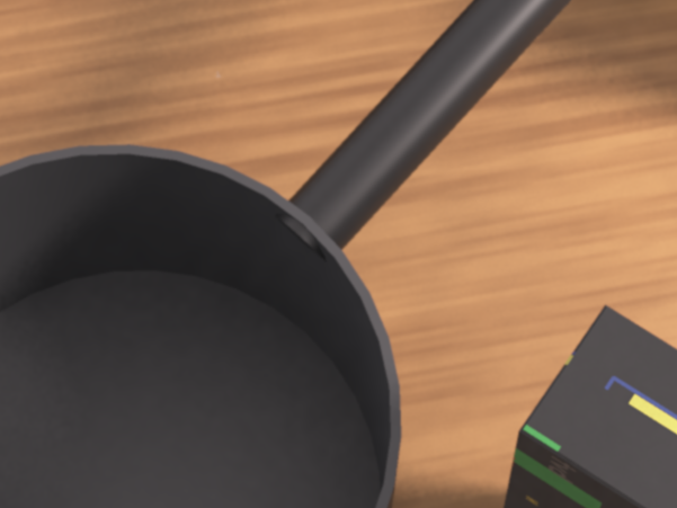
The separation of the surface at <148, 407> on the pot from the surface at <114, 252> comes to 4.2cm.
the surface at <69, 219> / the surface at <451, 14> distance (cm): 13.4
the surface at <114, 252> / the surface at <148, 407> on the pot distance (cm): 4.2
